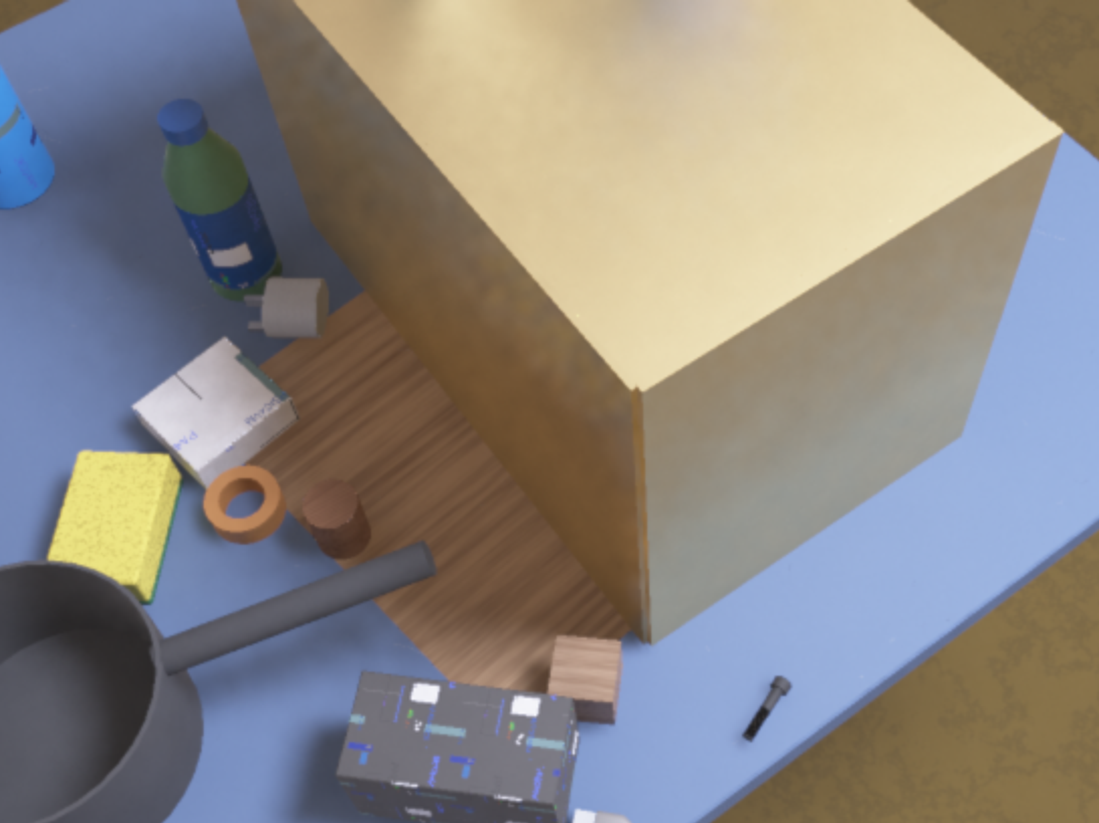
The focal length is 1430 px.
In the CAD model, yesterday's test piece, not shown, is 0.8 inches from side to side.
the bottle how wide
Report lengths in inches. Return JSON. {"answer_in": 2.1}
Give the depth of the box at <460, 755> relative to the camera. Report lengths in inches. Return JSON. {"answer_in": 32.3}
